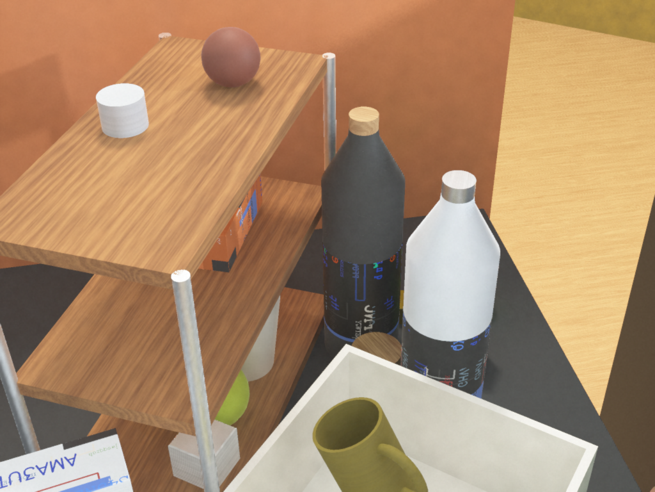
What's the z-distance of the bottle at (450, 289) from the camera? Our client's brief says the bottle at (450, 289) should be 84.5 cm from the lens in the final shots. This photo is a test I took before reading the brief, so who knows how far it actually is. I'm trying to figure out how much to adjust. Depth: 83.6 cm.
